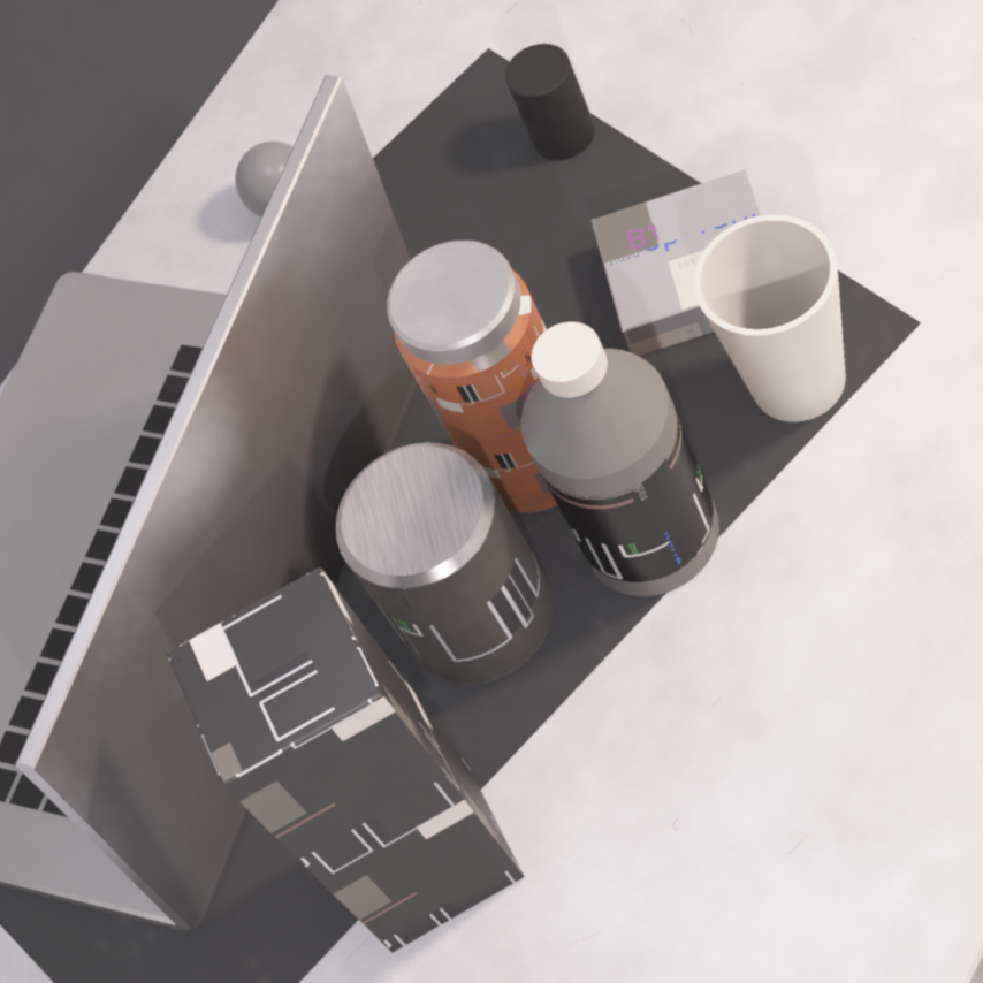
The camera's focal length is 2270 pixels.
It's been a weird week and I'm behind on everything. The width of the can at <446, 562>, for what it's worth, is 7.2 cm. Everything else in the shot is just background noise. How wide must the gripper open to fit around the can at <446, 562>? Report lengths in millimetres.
72 millimeters wide.

